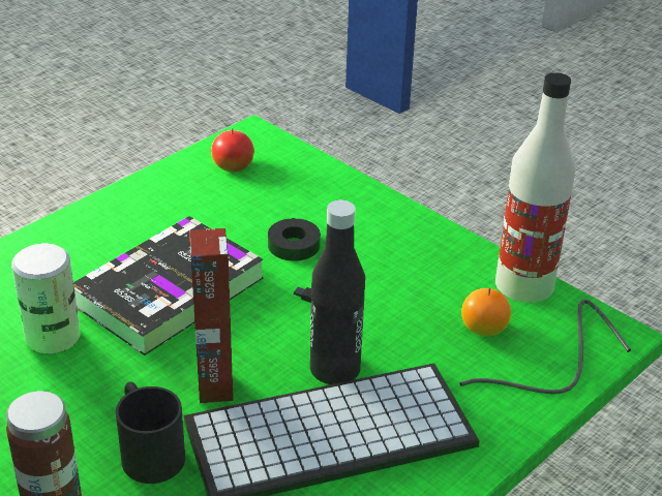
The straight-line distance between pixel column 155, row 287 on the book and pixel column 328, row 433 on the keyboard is 0.31 meters.
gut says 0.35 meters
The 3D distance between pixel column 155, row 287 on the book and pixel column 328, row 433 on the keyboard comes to 0.31 meters.
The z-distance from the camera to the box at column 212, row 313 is 1.25 meters.
